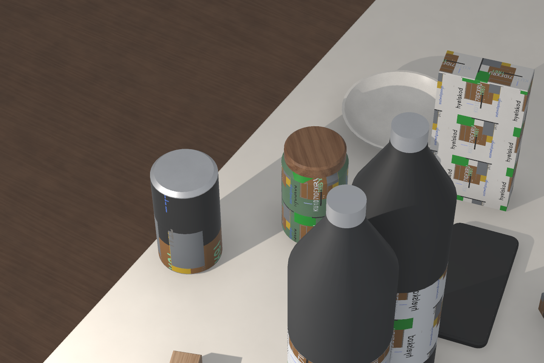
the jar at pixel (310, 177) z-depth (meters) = 1.268
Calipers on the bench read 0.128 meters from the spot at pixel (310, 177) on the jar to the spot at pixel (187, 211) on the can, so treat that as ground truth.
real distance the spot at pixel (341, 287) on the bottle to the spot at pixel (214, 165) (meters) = 0.315
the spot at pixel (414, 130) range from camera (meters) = 1.043
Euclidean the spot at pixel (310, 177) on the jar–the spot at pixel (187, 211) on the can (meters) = 0.128
